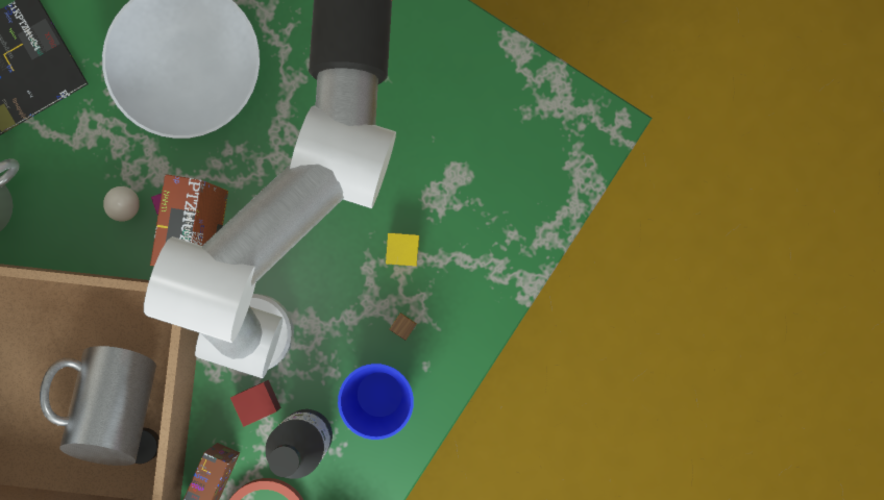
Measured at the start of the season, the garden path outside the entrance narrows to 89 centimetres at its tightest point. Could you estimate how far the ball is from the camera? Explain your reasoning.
Actual span ≈ 3.8 cm
Endpoints: (109, 191), (133, 216)
Span in pixels = √((133 − 109)² + (216 − 191)²) = 35 px
Focal length ≈ 1400 px
Depth = focal length × actual span ÷ span in pixels = 1400 × 3.8 ÷ 35 = 152.0 cm
